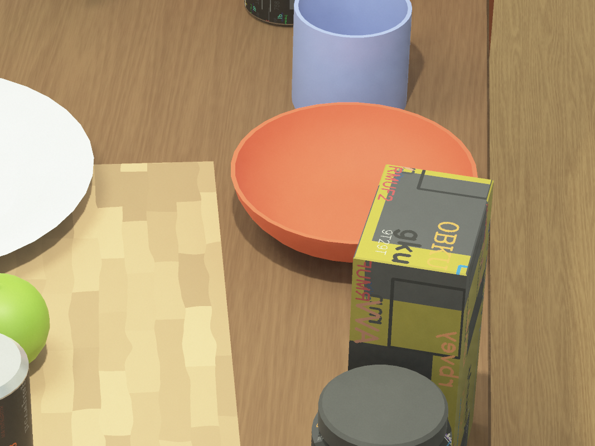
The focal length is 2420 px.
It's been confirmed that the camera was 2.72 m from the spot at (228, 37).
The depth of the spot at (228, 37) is 2.72 m.
